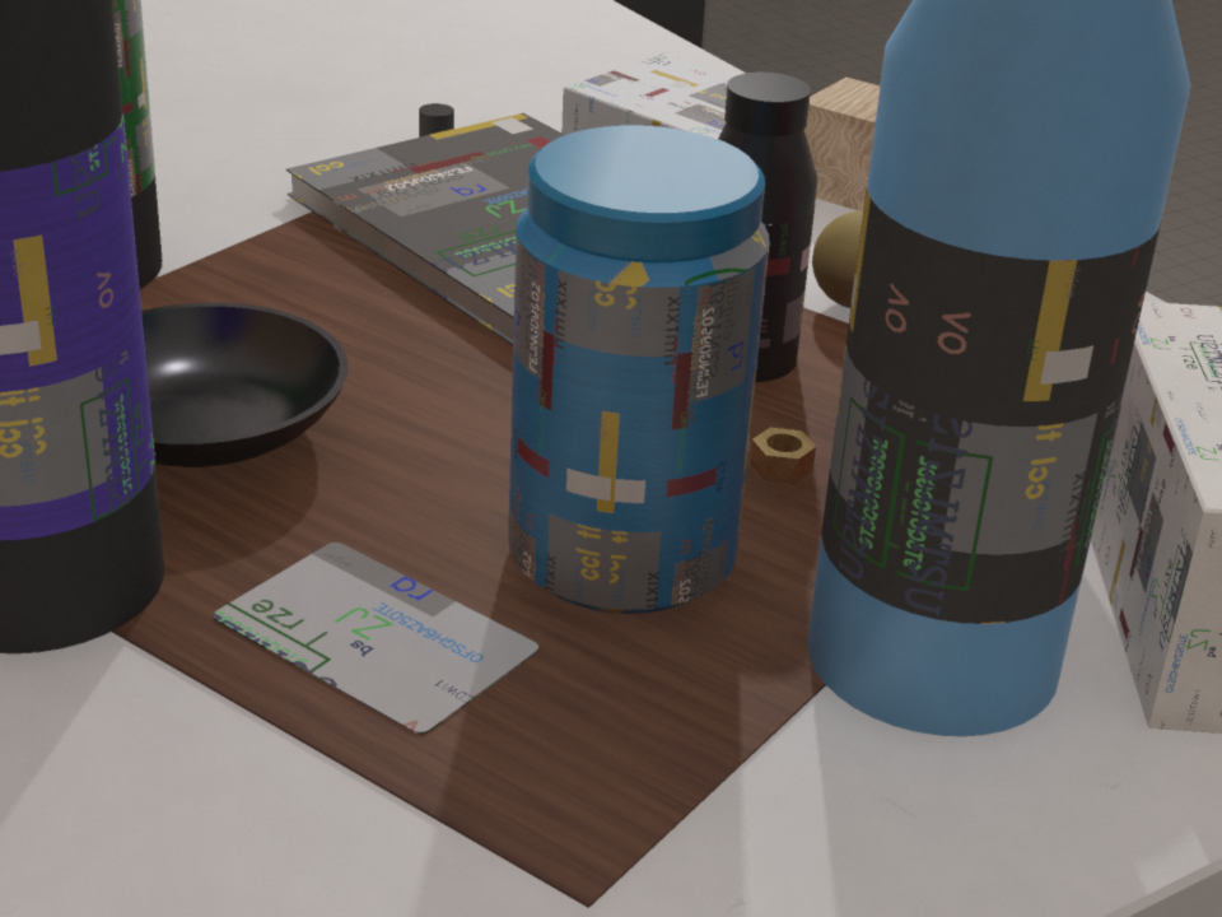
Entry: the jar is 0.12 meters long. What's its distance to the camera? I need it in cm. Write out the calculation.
Actual span ≈ 12.0 cm (given)
Edge pixels: (632, 613), (645, 127)
Span in the image = sqrt((645 - 632)^2 + (613 - 127)^2) = 486 px
Focal length ≈ 1860 px
Distance from the camera = focal length * actual span / span in the image = 1860 * 12.0 / 486 = 45.9 cm
